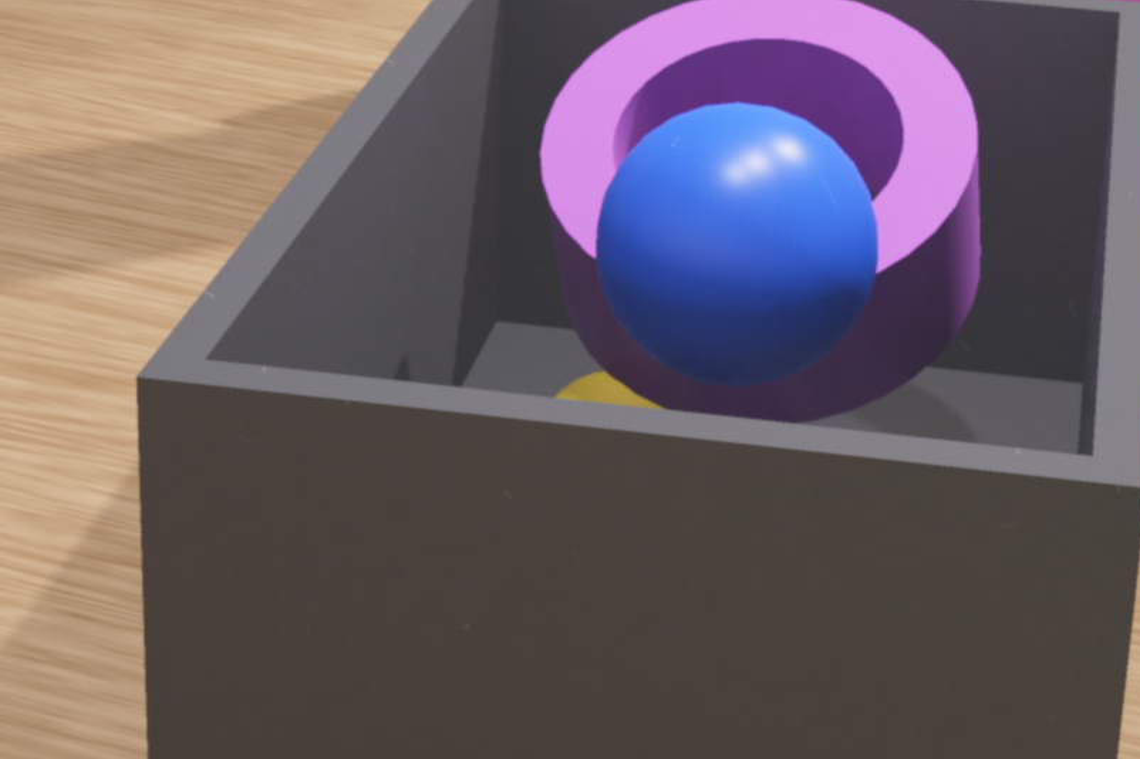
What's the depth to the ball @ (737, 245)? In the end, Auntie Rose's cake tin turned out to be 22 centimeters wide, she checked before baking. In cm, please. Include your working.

Physical span: about 6.5 cm
Endpoints: (596, 245), (877, 245)
Span in the image = 877 - 596 = 281 px
Focal length: about 2880 px
Distance from the camera = focal length * physical span / span in the image = 2880 * 6.5 / 281 = 66.6 cm
